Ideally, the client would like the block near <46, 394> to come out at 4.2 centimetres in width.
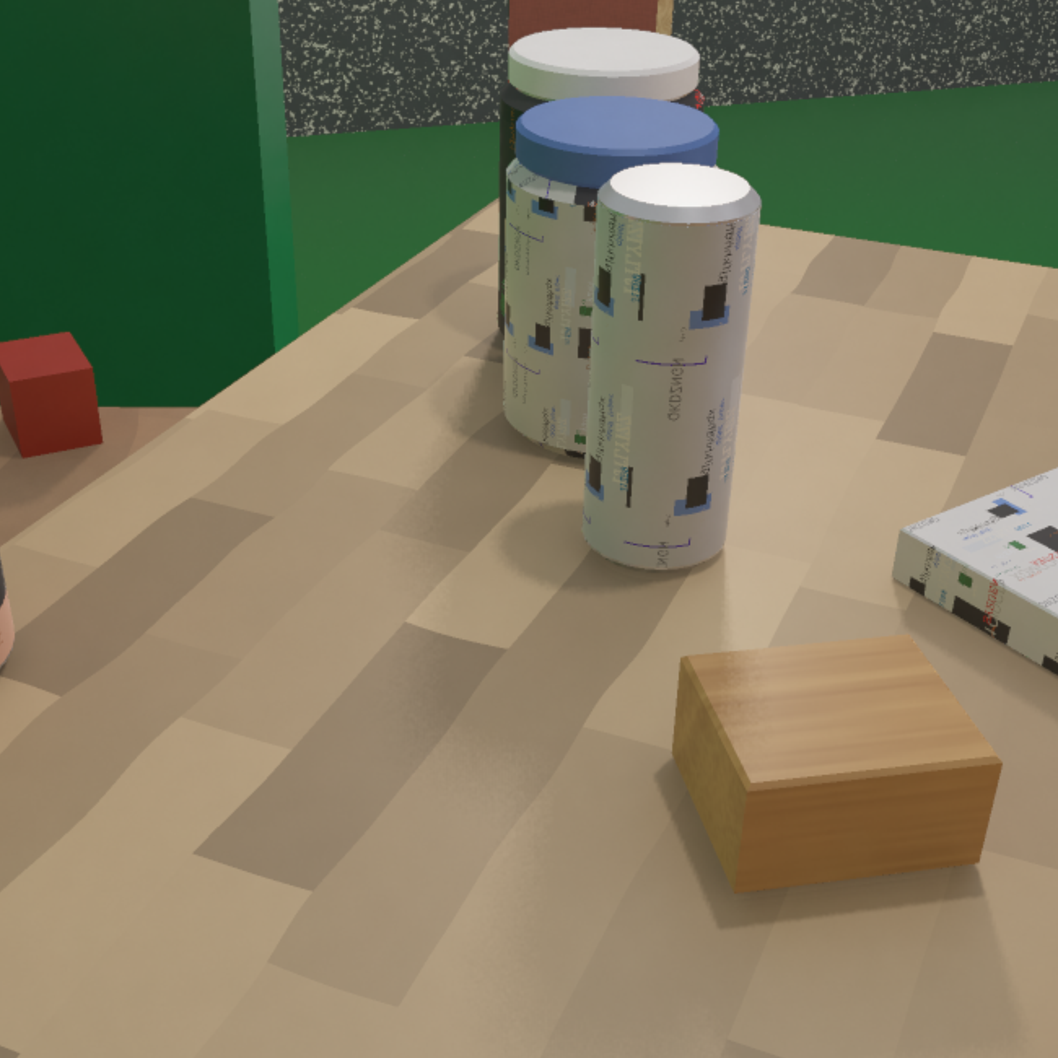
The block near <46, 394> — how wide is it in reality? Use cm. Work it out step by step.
Depth: about 61.8 cm
Opposite edges: (1, 402), (92, 386)
Apparent size = sqrt((92 - 1)^2 + (402 - 386)^2) = 92 px
Focal length: about 1550 px
Real size = depth * apparent size / focal length = 61.8 * 92 / 1550 = 3.7 cm
